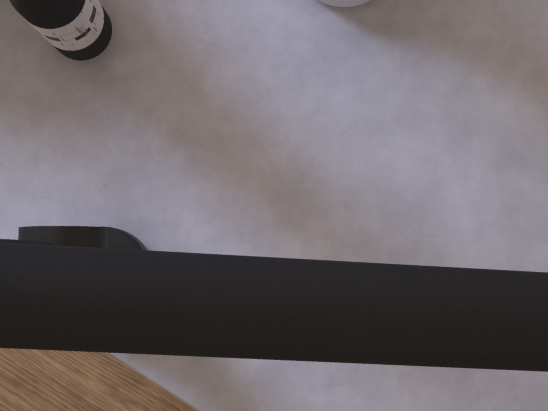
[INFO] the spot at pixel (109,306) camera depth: 42 cm.
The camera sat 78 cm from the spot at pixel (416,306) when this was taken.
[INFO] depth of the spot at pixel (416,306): 78 cm.
